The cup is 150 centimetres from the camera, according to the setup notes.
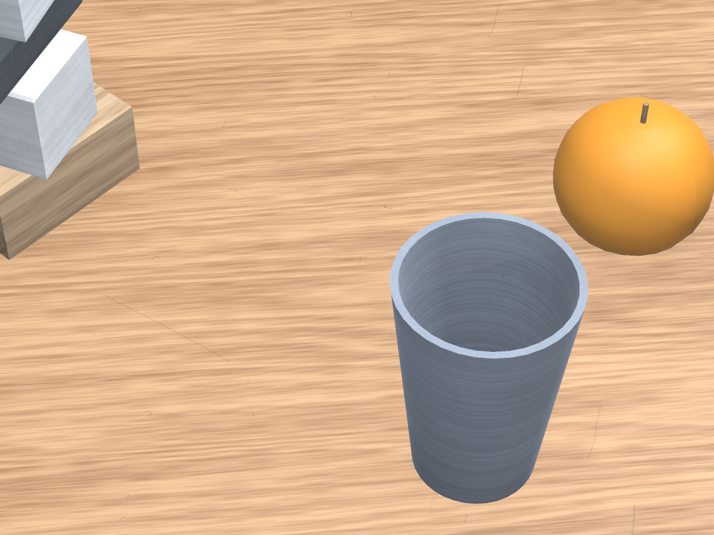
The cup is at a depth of 150 centimetres.
